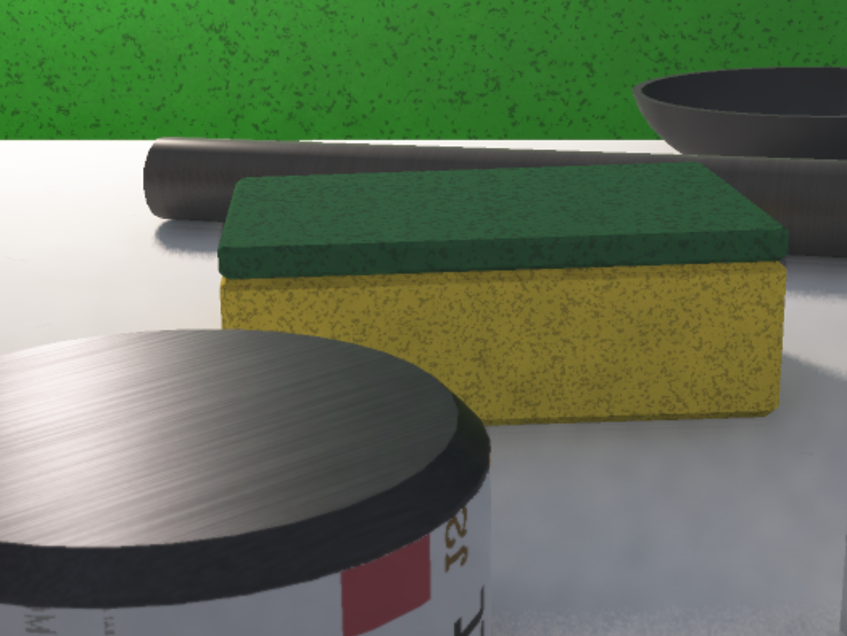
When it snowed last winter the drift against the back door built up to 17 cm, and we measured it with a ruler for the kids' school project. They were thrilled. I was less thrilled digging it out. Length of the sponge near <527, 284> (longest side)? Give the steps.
Distance: about 27.3 cm
Opposite edges: (221, 305), (784, 287)
Size in pixels = sqrt((784 - 221)^2 + (305 - 287)^2) = 563 px
Focal length: about 1500 px
True size = distance * size in pixels / focal length = 27.3 * 563 / 1500 = 10.2 cm
